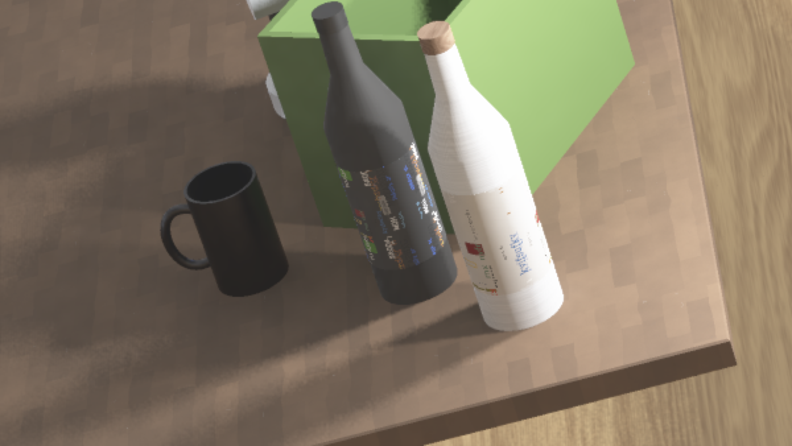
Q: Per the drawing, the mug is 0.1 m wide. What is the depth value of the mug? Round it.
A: 3.5 m
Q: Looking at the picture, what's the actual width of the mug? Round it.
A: 0.1 m
